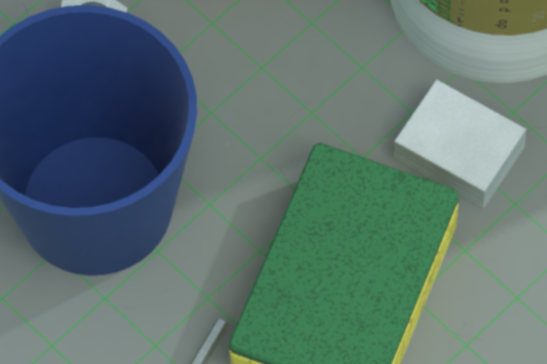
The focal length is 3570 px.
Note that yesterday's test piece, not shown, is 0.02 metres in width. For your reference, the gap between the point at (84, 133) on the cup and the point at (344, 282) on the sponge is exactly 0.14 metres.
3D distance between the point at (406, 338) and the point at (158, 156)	0.13 metres.
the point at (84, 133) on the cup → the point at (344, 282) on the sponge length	0.14 metres.
